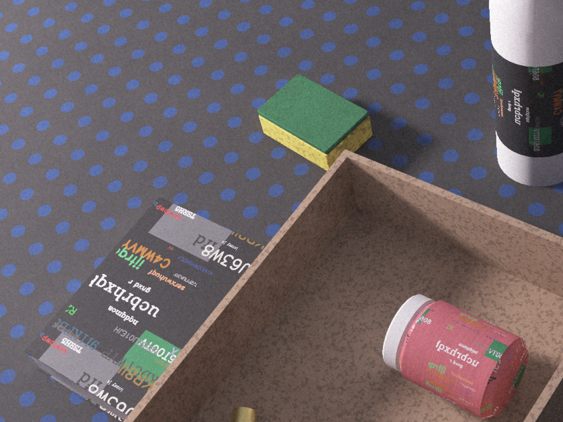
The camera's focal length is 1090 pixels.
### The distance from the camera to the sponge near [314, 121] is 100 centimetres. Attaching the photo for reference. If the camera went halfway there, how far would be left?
That would be 50 centimetres.

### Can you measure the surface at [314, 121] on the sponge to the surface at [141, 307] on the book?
23.6 centimetres

